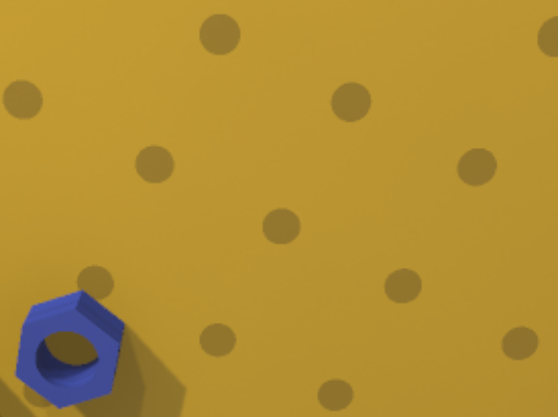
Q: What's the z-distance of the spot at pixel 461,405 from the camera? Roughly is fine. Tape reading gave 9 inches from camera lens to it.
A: 9 inches
